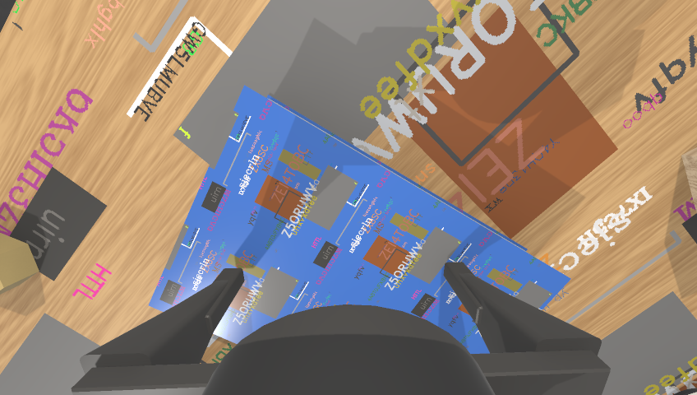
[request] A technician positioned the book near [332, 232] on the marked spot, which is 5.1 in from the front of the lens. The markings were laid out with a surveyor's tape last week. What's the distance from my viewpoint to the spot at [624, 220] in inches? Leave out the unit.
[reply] 6.6
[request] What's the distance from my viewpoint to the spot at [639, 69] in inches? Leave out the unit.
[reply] 5.6
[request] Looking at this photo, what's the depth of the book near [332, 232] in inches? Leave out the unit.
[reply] 5.1
